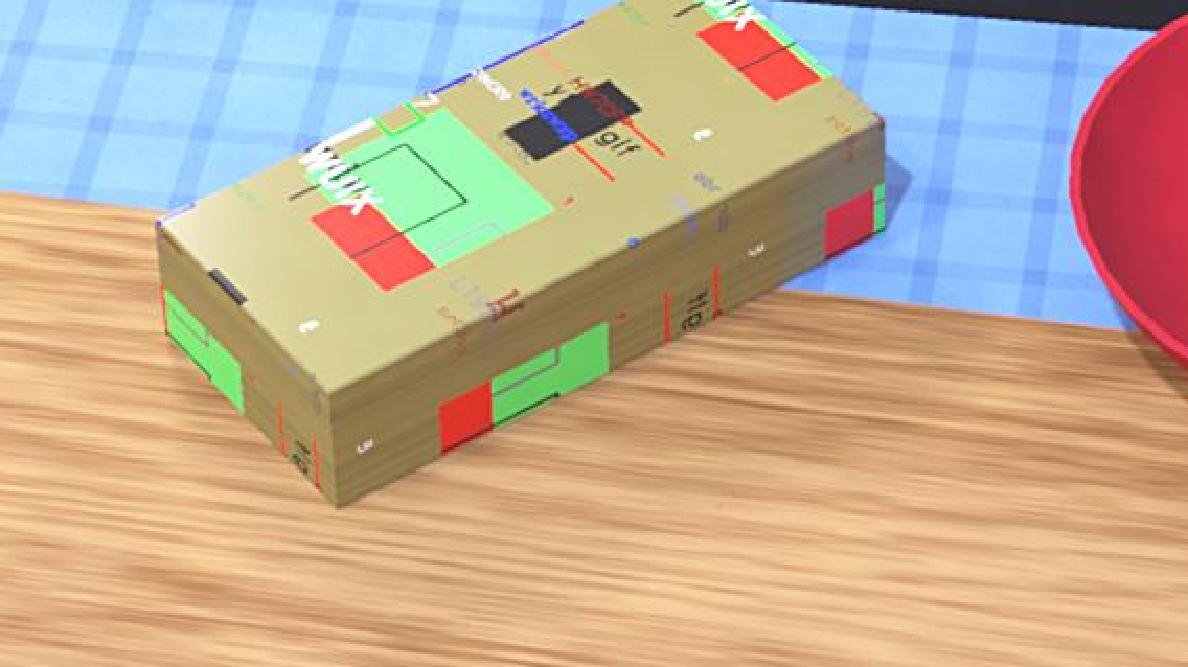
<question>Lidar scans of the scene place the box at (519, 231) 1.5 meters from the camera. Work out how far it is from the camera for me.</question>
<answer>1.5 meters</answer>
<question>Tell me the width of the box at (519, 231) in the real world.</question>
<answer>0.09 meters</answer>
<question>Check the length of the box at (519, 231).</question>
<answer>0.19 meters</answer>
